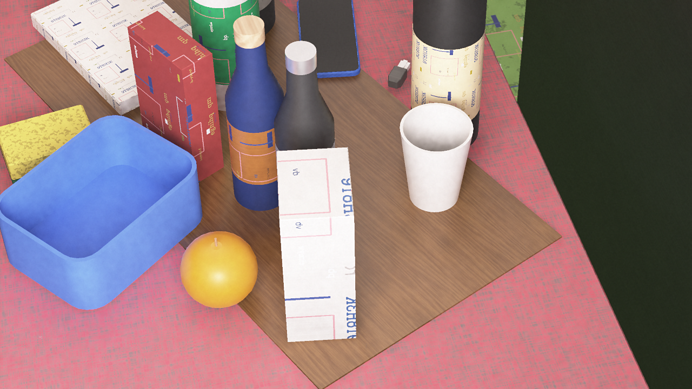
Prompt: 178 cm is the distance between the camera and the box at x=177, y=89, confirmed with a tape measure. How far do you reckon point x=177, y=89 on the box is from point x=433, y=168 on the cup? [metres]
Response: 0.31

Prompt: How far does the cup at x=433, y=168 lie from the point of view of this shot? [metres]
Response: 1.77

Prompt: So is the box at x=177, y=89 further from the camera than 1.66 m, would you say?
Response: Yes

